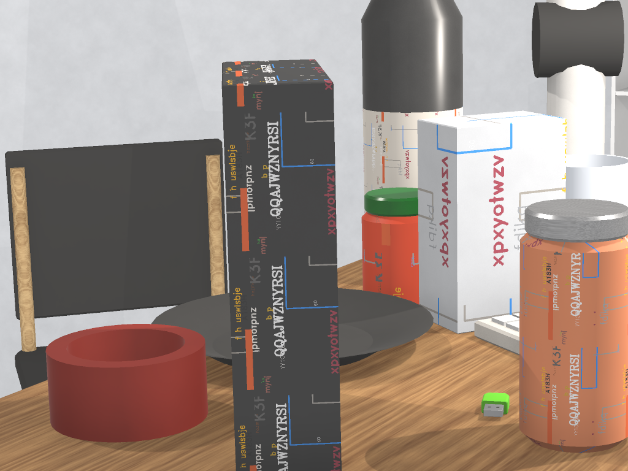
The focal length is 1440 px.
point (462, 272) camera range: 1100 millimetres
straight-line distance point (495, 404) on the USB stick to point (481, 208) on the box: 220 millimetres
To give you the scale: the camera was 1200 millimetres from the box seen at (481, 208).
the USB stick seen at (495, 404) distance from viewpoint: 1005 millimetres
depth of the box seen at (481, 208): 1200 millimetres
